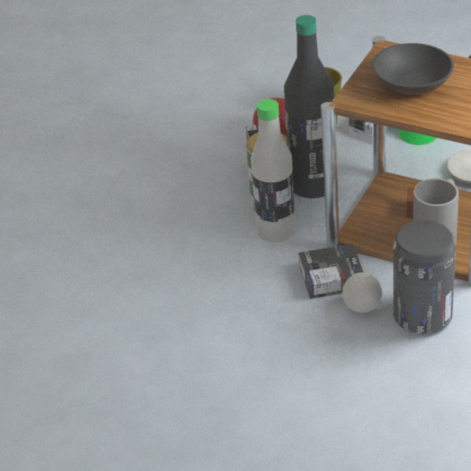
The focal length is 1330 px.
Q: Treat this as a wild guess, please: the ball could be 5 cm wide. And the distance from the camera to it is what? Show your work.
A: Actual size ≈ 5.6 cm
Endpoints: (342, 292), (382, 292)
Apparent size = 382 − 342 = 40 px
Distance from the camera = focal length × actual size / apparent size = 1330 × 5.6 / 40 = 186.2 cm
